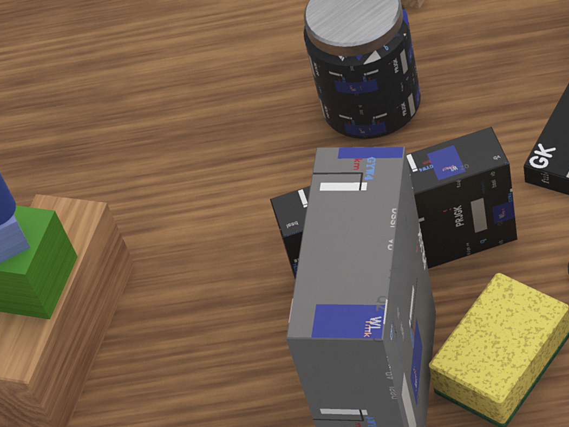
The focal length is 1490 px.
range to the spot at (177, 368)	111.5 cm.
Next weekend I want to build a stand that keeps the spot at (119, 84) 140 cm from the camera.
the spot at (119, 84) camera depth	130.8 cm.
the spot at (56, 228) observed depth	105.3 cm.
